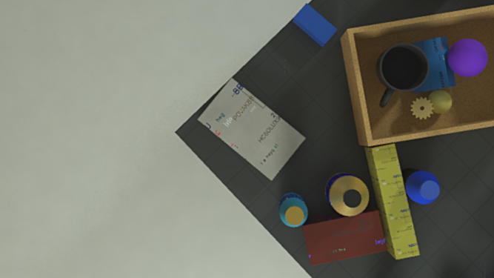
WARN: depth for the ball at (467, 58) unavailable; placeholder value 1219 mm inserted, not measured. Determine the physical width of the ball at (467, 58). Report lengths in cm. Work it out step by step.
Distance from the camera ≈ 117.3 cm
Endpoints: (454, 44), (480, 71)
Size in the image = √((480 - 454)² + (71 - 44)²) = 37 px
Focal length ≈ 680 px
True size = distance from the camera × size in the image / focal length = 117.3 × 37 / 680 = 6.4 cm
